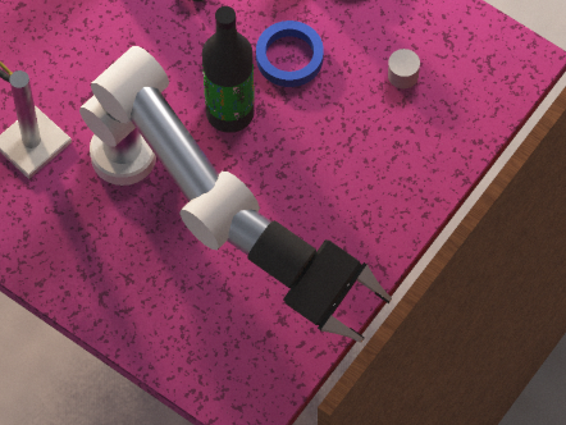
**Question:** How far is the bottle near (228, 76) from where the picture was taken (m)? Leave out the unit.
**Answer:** 3.89

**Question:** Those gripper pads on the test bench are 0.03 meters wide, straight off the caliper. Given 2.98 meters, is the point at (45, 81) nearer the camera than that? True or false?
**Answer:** False

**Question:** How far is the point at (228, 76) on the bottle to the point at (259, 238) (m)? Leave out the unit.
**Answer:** 0.32

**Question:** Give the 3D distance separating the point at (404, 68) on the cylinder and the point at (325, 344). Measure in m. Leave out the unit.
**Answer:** 0.47

